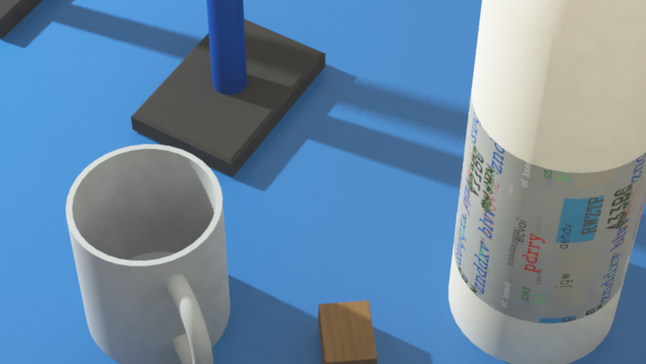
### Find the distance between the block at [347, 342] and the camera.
about 755 millimeters

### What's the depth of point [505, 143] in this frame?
about 659 millimeters

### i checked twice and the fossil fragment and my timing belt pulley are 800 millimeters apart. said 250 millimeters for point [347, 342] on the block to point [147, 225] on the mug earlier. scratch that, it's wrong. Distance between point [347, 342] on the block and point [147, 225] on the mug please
about 127 millimeters

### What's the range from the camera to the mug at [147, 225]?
about 795 millimeters

